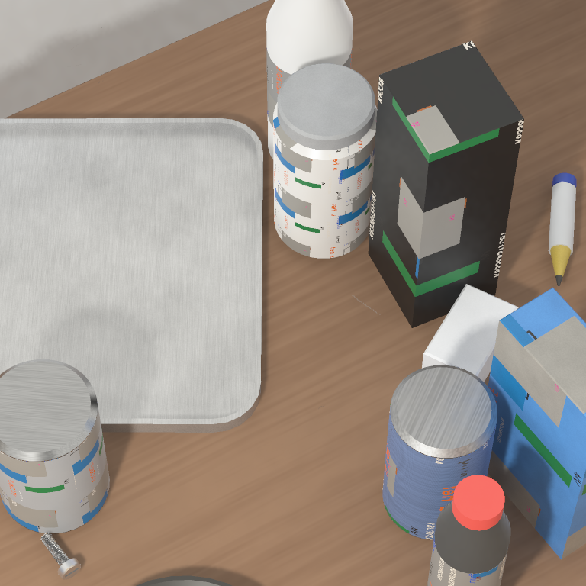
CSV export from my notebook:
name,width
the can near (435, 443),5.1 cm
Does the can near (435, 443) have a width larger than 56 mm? No.
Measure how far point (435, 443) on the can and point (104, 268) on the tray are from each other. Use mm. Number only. 260
